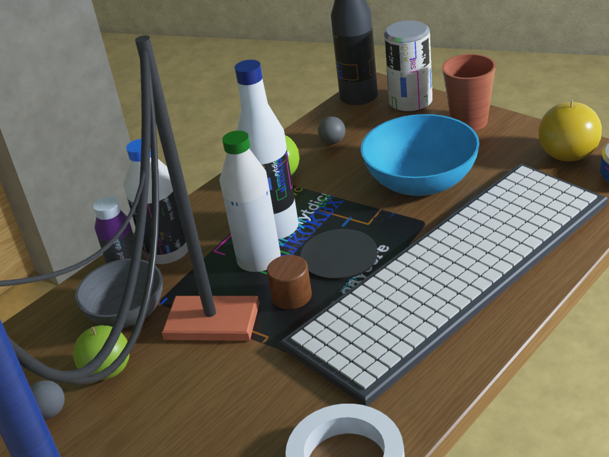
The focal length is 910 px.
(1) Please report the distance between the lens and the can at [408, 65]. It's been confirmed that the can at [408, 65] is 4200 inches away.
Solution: About 51.8 inches, going by the photo. Is 4200 inches a typo?
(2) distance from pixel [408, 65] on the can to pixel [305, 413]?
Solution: 23.5 inches
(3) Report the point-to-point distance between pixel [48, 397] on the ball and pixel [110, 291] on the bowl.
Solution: 7.4 inches
